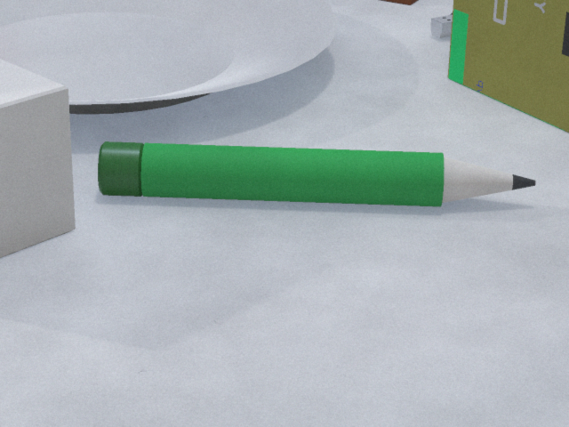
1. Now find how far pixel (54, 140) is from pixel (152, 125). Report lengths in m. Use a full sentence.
The Euclidean distance from pixel (152, 125) to pixel (54, 140) measures 0.101 m.
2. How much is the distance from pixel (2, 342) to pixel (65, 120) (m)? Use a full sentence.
The segment joining pixel (2, 342) and pixel (65, 120) has a length of 0.077 m.
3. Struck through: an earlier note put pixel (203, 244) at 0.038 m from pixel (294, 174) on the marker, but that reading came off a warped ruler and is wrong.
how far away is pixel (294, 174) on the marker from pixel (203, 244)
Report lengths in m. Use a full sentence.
From pixel (294, 174) on the marker to pixel (203, 244) it is 0.04 m.
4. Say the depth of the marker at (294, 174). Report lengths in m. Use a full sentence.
The depth of the marker at (294, 174) is 0.44 m.
